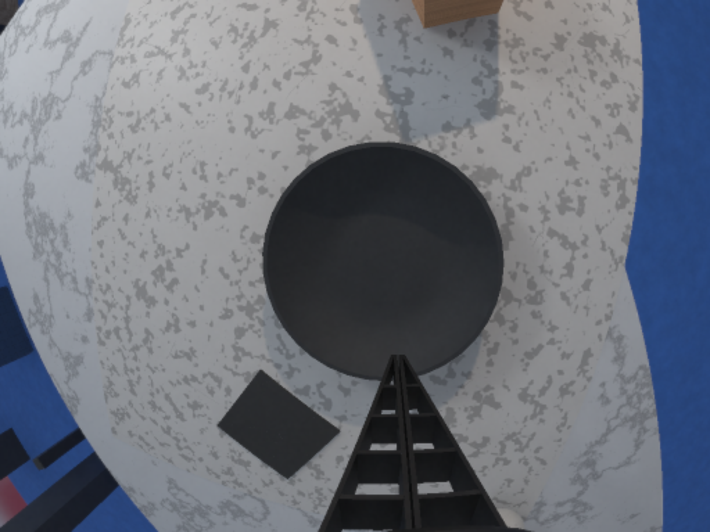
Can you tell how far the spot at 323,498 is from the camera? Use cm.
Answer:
28.2cm.
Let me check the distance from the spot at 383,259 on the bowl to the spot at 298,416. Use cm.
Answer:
13.9cm.
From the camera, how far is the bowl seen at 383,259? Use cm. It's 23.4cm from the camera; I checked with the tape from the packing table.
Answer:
23.4cm.
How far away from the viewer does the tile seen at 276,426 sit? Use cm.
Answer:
27.2cm.
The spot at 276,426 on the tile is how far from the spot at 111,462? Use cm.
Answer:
26.2cm.
